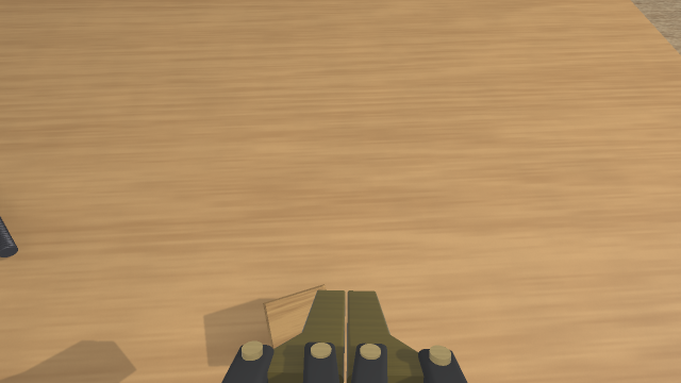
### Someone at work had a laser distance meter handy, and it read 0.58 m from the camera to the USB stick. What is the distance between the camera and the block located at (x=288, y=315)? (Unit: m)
0.172

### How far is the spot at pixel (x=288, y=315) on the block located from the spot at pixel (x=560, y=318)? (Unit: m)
0.169

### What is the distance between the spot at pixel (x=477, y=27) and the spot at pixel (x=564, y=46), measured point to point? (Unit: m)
0.092

